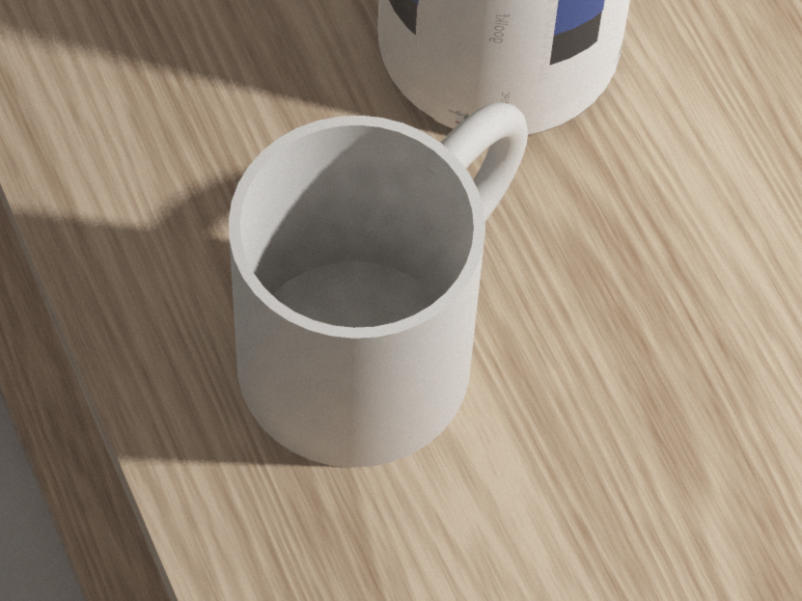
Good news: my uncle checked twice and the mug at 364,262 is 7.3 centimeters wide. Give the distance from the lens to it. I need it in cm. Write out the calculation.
Real span = 7.3 cm (given)
Endpoints: (229, 238), (477, 298)
Apparent span = √((477 - 229)² + (298 - 238)²) = 255 px
Focal length ≈ 2700 px
Depth = focal length · real span / apparent span = 2700 · 7.3 / 255 = 77.3 cm
